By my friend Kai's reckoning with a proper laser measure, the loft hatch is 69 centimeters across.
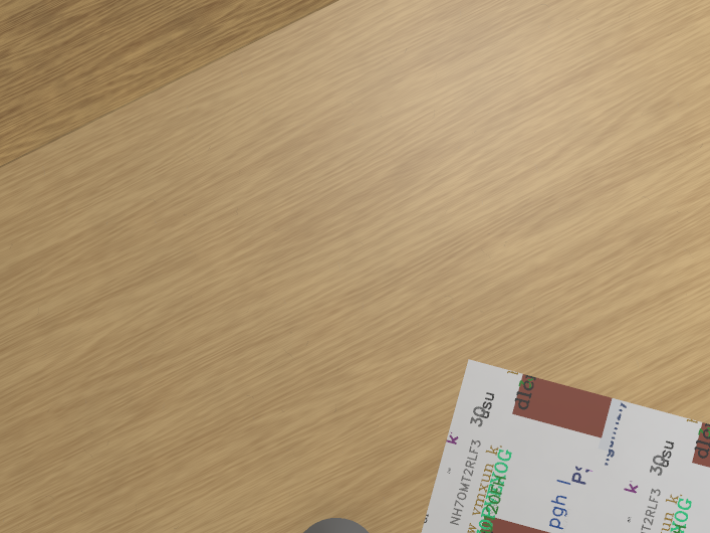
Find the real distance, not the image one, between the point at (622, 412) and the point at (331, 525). About 29 centimeters, straight-line.
